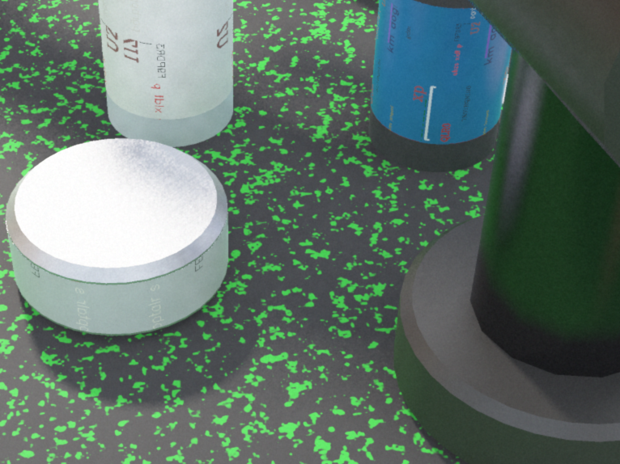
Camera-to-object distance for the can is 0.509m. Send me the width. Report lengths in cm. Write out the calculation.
Distance from the camera = 50.9 cm (from the question)
Edge pixels: (8, 236), (227, 236)
Size in the image = 227 - 8 = 219 px
Focal length ≈ 1350 px
Physical size = distance from the camera × size in the image / focal length = 50.9 × 219 / 1350 = 8.3 cm
